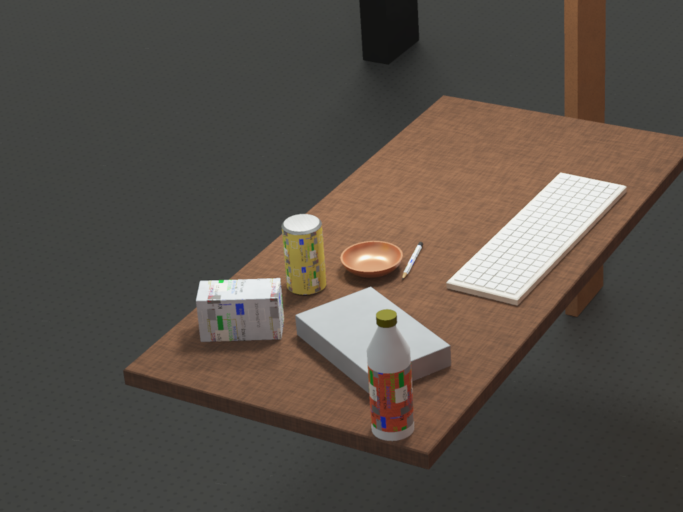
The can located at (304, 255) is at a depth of 2.97 m.
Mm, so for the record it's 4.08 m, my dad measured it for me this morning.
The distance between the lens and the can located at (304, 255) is 4.08 m.
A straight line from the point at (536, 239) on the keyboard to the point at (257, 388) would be 0.83 m long.
